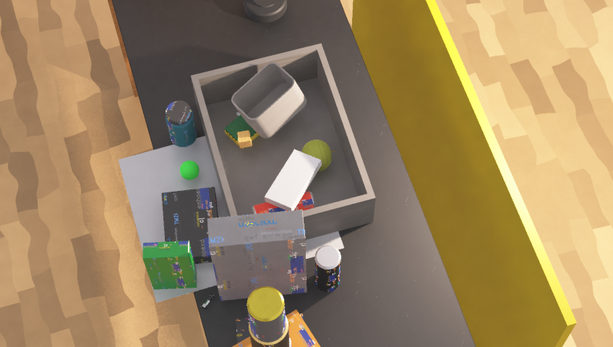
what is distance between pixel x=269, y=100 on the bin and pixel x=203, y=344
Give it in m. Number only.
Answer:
0.86
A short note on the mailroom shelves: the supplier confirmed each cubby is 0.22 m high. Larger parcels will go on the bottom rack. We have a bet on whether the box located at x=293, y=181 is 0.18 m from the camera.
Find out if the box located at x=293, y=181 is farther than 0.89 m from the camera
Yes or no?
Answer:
Yes.
